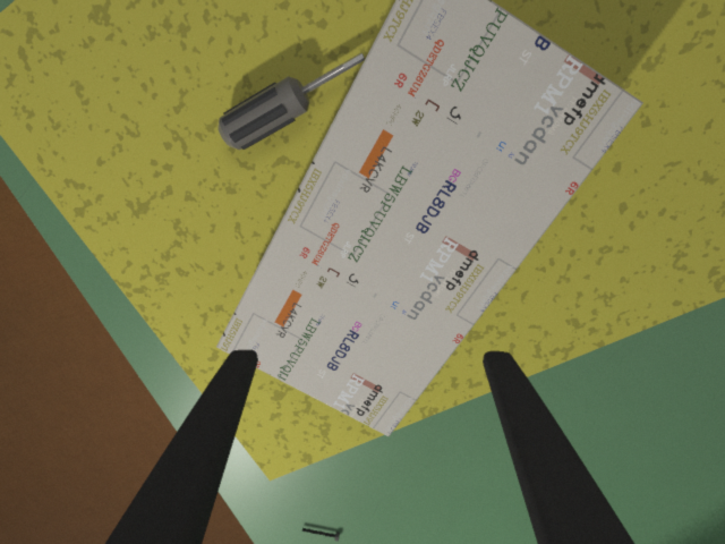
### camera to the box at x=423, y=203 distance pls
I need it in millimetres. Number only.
192

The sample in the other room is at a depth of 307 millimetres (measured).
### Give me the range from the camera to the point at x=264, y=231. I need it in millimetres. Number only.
240

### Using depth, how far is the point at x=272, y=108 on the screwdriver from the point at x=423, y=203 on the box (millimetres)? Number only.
81

